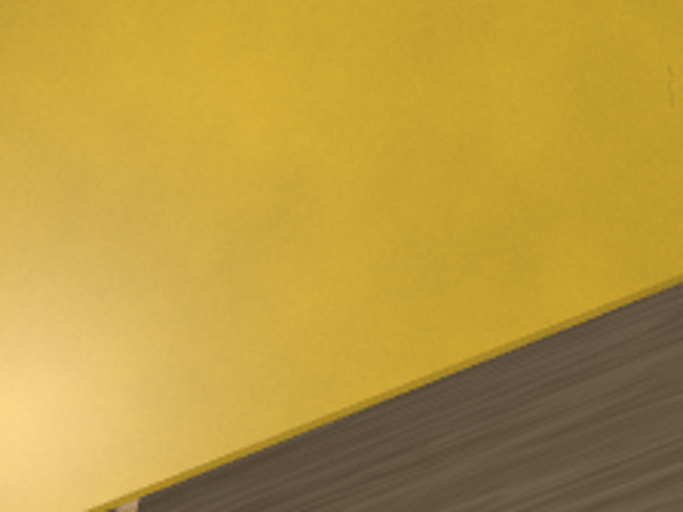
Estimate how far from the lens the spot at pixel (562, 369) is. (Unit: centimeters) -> 78.1 cm
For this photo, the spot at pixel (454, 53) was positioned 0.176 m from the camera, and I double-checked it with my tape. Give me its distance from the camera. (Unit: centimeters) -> 17.6 cm
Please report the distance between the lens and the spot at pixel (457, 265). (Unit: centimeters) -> 17.9 cm
